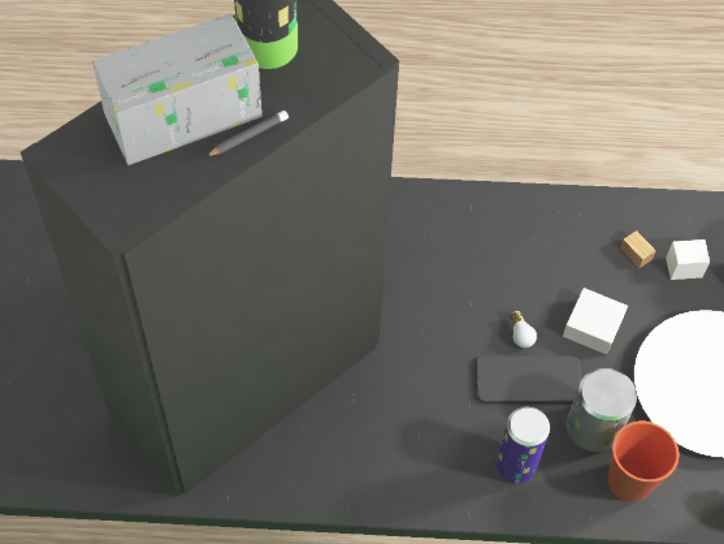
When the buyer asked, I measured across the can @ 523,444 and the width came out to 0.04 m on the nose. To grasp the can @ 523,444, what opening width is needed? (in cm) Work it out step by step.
Real size = 4.0 cm (given)
So the width is 4.0 cm.
